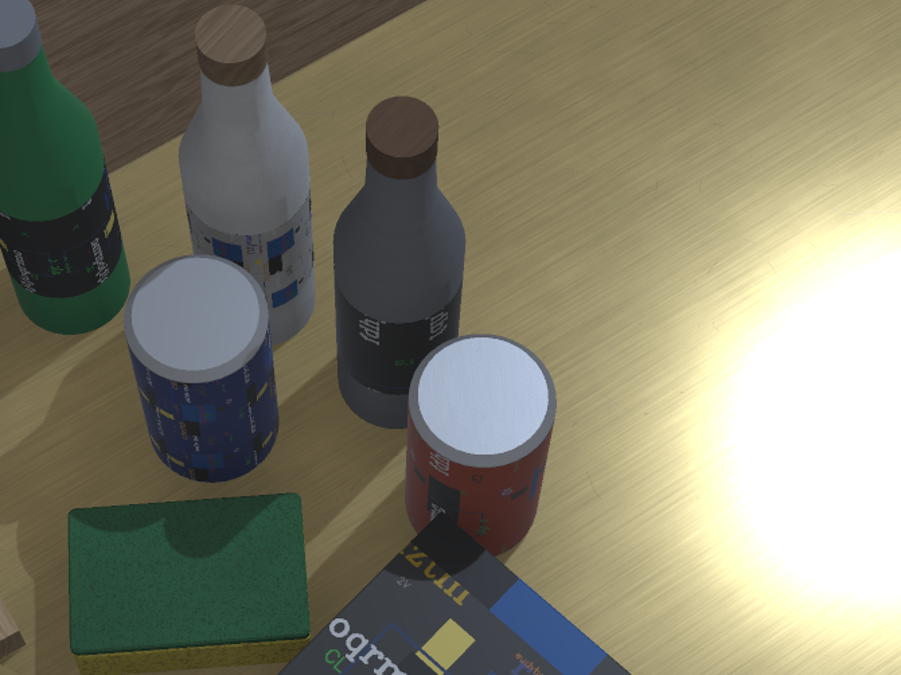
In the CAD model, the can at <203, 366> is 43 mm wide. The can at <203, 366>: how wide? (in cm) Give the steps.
Actual size: about 4.3 cm (your figure)
No estimate is needed, so the answer is 4.3 cm.
